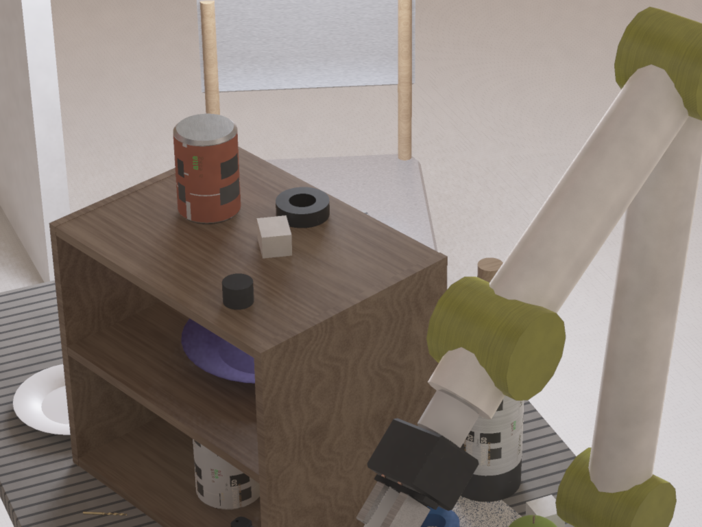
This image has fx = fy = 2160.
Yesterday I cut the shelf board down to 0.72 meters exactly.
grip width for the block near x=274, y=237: 0.04 meters
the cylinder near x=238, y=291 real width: 0.03 meters
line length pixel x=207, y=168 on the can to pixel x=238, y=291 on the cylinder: 0.19 meters
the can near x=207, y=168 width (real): 0.07 meters
